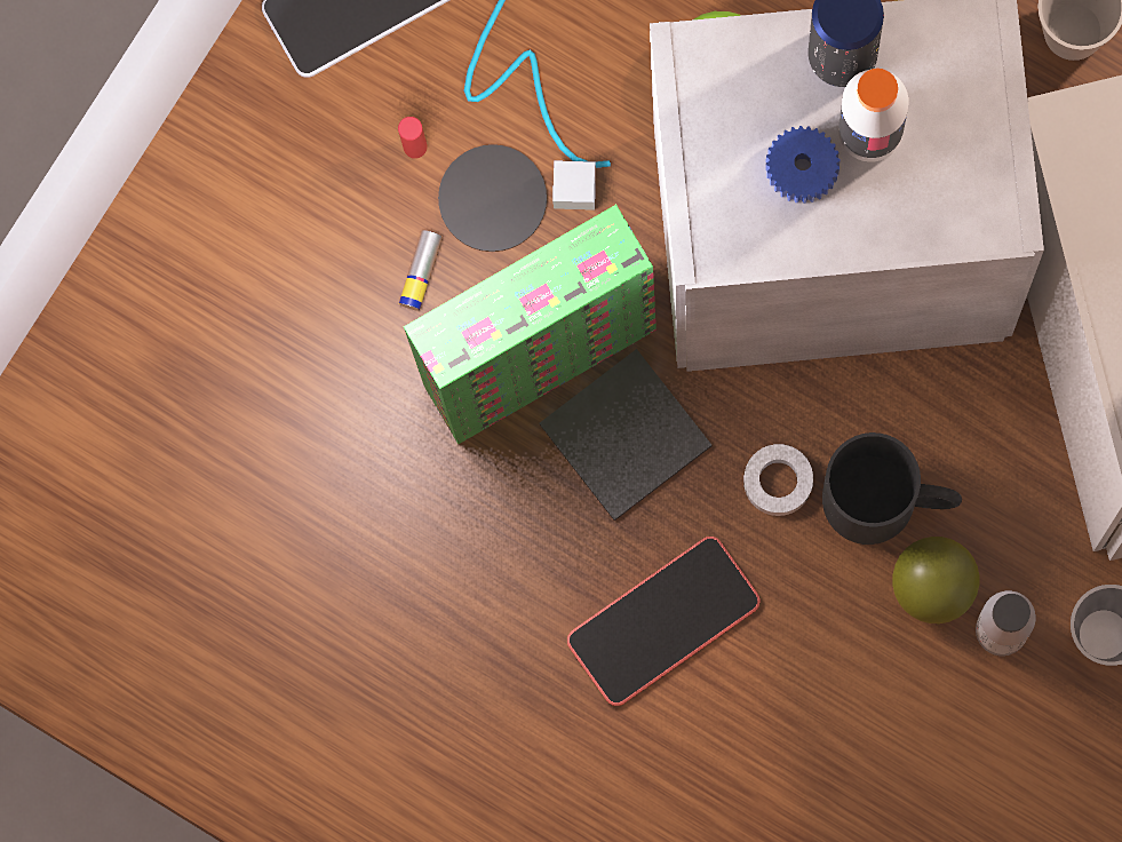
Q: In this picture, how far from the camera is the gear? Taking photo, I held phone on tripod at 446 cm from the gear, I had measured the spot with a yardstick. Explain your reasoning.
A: Depth ≈ 446.0 cm (given)
No estimate is needed, so the answer is 446.0 cm.
